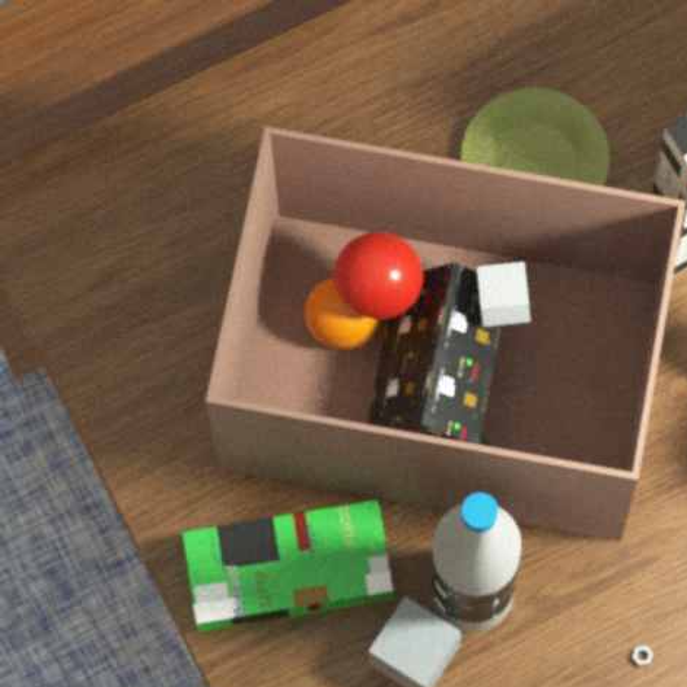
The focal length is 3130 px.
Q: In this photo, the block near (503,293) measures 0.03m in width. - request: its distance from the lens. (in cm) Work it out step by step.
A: Real size ≈ 3.0 cm (your figure)
Edges: (480, 296), (526, 292)
Size in pixels = √((526 − 480)² + (296 − 292)²) = 46 px
Distance = focal length × real size / size in pixels = 3130 × 3.0 / 46 = 204.1 cm
